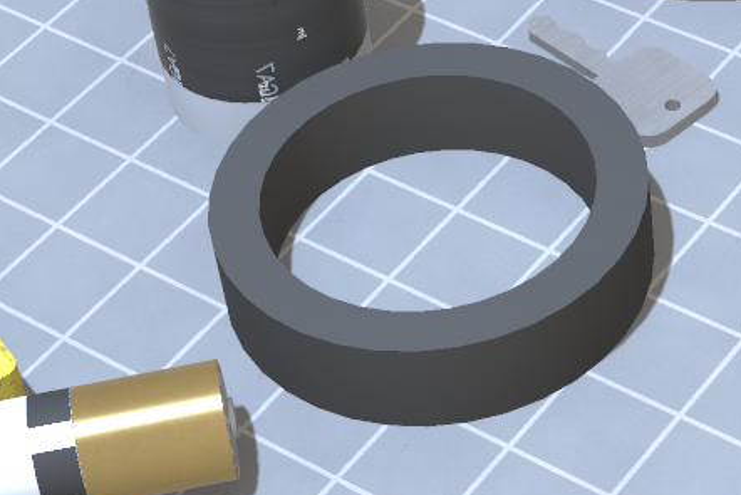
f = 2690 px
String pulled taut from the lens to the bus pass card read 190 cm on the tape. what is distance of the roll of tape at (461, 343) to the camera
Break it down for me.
Real size ≈ 9.6 cm
Endpoints: (222, 281), (649, 186)
Apparent size = √((649 - 222)² + (281 - 186)²) = 437 px
Distance from the camera = focal length · real size / apparent size = 2690 · 9.6 / 437 = 59.1 cm
